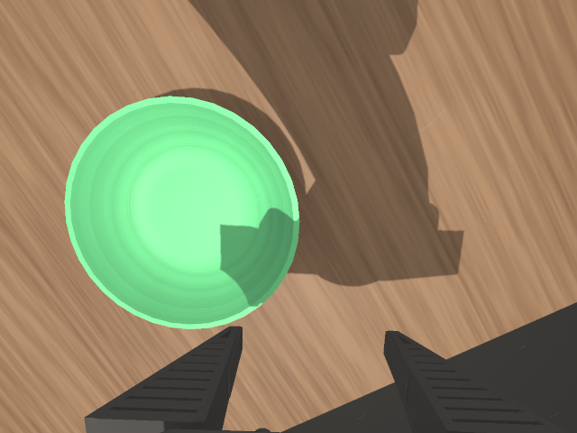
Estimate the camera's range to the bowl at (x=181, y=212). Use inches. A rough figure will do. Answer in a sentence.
The bowl at (x=181, y=212) sits about 8 in away.
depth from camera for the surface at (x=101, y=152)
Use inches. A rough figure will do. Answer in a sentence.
Its depth is about 7 in.
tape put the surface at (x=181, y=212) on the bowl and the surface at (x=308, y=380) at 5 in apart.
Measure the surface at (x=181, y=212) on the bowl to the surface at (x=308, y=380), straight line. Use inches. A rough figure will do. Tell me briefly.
Using the given value, 5 in.
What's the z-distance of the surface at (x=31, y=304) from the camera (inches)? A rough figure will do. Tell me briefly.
Depth: 8 in.
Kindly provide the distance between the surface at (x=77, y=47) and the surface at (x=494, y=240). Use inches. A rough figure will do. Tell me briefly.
9 in
